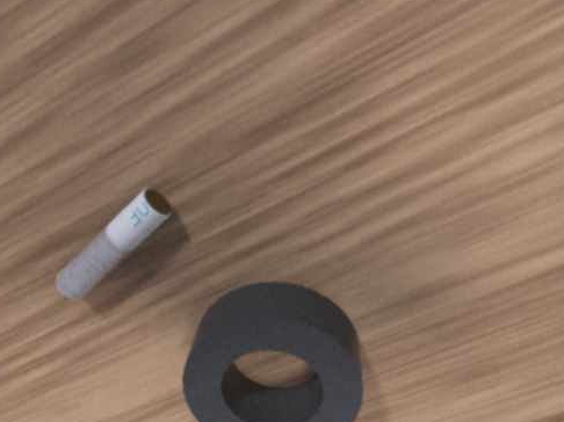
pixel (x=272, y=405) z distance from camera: 19 cm
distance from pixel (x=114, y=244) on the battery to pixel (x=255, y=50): 7 cm
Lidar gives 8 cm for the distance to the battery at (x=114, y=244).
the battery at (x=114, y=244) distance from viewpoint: 8 cm
